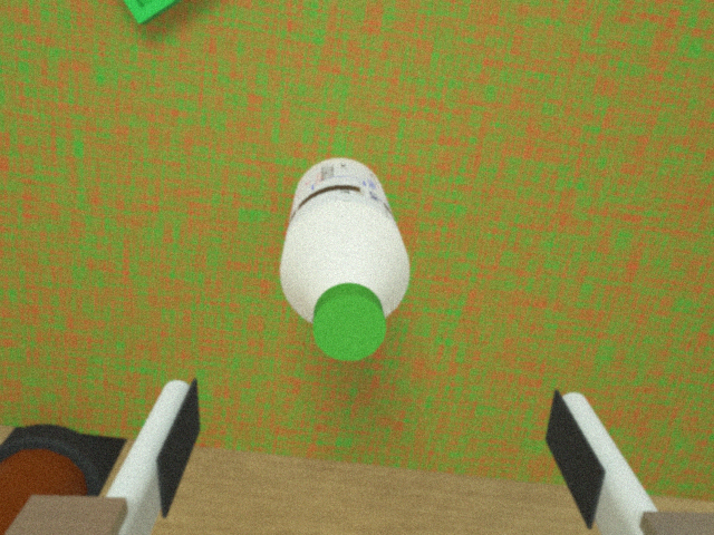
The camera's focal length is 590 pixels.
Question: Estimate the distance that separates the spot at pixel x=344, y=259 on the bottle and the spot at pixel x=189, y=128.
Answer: 0.2 metres

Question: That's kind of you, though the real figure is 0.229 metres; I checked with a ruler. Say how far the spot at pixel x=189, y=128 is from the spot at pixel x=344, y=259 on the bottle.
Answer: 0.229 metres

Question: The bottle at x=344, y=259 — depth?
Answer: 0.3 metres

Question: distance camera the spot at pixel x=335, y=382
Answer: 0.55 metres

